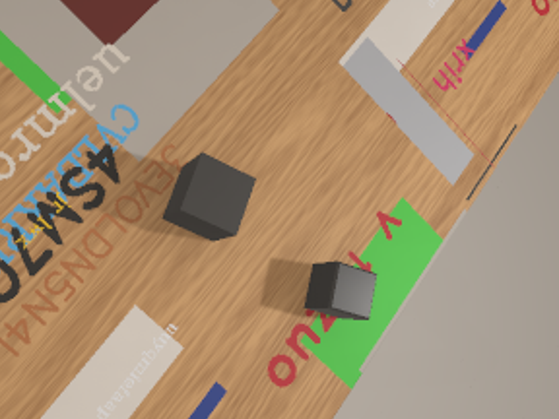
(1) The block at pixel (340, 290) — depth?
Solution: About 33 cm from the camera.
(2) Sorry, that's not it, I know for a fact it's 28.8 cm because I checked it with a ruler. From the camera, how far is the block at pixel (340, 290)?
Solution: You said it's 28.8 cm.
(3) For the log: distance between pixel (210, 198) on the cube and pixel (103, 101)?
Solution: I get 7.9 cm.
